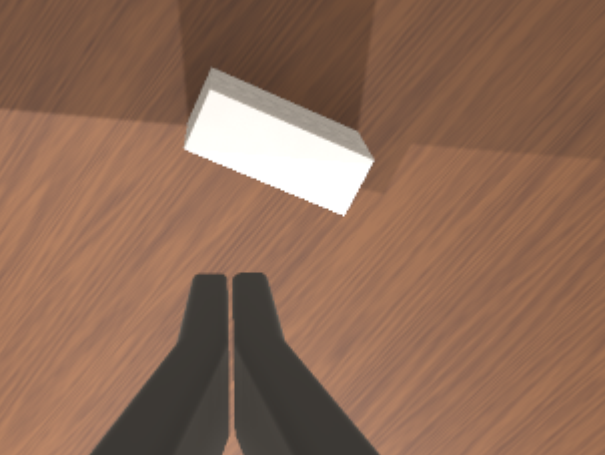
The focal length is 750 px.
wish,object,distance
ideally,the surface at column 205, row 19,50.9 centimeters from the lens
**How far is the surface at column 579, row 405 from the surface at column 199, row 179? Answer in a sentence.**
Measured in 3D, the distance from the surface at column 579, row 405 to the surface at column 199, row 179 is 33.6 centimeters.

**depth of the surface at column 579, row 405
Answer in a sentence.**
The distance between the lens and the surface at column 579, row 405 is 58.6 centimeters.

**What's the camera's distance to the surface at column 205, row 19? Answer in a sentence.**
The camera is separated from the surface at column 205, row 19 by 44.3 centimeters.

